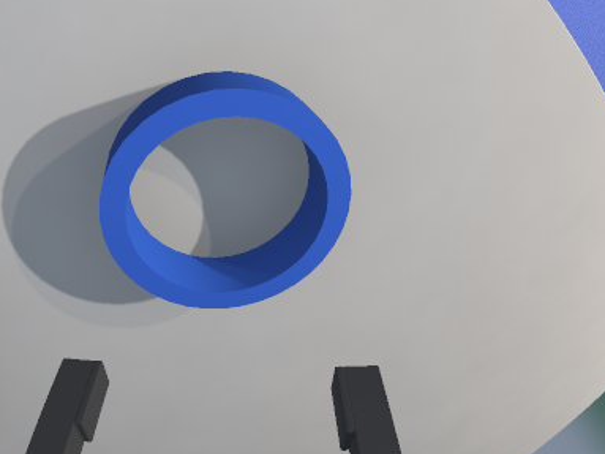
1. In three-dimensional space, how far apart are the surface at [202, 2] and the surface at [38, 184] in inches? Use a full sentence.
From the surface at [202, 2] to the surface at [38, 184] it is 3.7 inches.
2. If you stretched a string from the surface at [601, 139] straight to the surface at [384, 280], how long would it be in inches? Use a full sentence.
A straight line from the surface at [601, 139] to the surface at [384, 280] would be 6.8 inches long.
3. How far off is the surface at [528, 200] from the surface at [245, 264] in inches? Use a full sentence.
Between the surface at [245, 264] and the surface at [528, 200], the distance is 6.8 inches.
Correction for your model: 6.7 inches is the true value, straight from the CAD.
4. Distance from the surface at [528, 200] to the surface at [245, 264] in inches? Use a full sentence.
The distance from the surface at [245, 264] to the surface at [528, 200] is 6.7 inches.
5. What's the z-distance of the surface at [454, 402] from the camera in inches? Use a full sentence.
The distance from the camera to the surface at [454, 402] is 14.3 inches.
